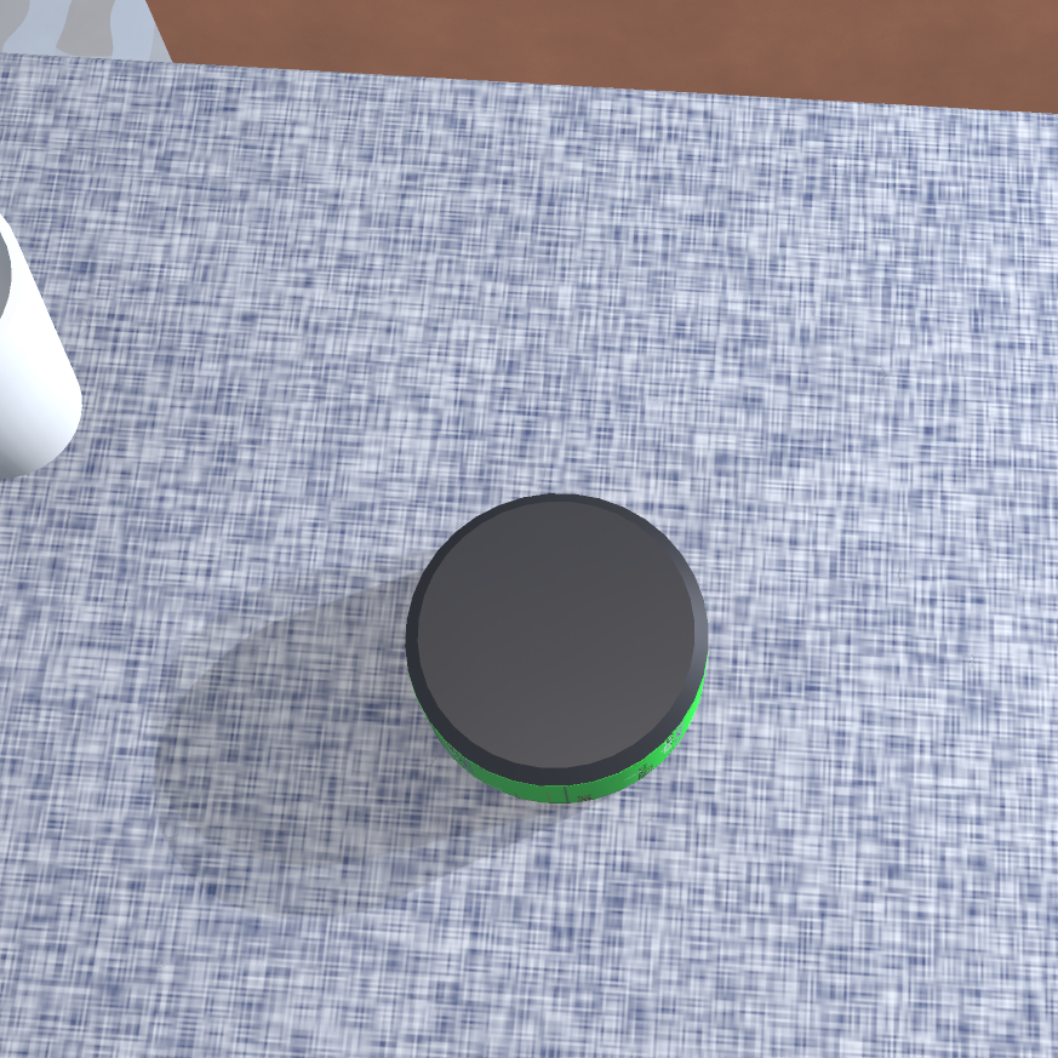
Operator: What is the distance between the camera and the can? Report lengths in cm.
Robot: 46.7
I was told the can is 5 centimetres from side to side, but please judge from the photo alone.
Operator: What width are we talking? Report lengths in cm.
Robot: 8.4
